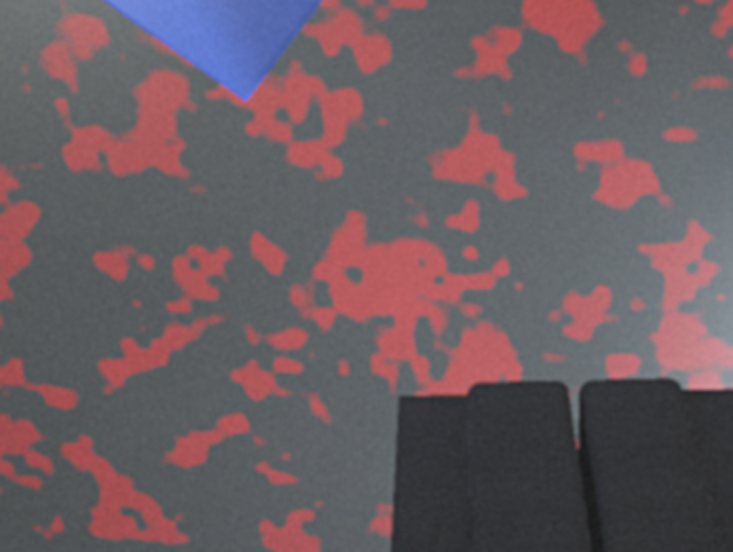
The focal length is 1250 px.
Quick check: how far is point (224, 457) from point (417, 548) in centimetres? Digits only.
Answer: 10.6
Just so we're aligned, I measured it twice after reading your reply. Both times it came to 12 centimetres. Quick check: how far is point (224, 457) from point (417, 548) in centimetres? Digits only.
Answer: 12
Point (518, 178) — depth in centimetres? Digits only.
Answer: 18.8
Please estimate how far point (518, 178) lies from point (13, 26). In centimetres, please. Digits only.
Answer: 7.9
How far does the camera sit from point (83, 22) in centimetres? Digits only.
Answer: 18.7
